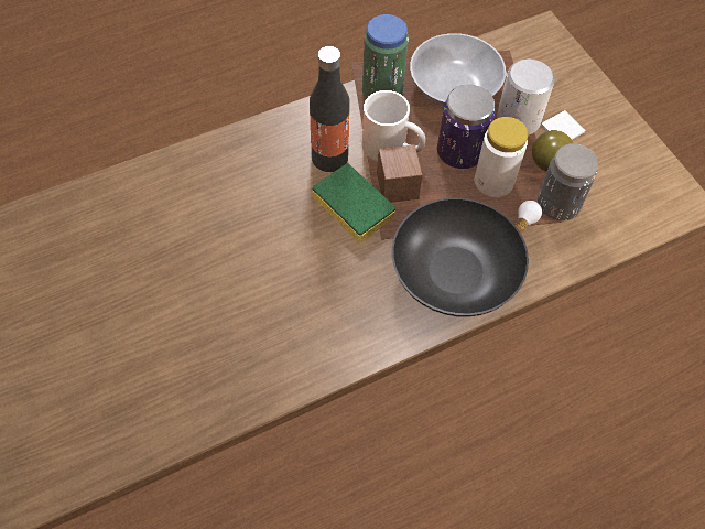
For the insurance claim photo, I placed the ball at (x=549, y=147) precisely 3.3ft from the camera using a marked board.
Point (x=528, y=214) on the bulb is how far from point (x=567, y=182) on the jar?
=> 0.2ft
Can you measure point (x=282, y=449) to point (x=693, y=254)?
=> 3.3ft
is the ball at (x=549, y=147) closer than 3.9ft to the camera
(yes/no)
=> yes
